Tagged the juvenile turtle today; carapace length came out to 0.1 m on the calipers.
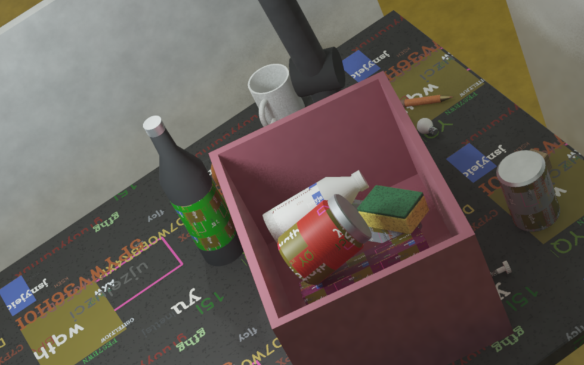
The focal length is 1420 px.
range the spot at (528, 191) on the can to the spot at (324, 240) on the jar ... 0.34 m
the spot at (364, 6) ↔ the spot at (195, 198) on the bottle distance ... 0.69 m
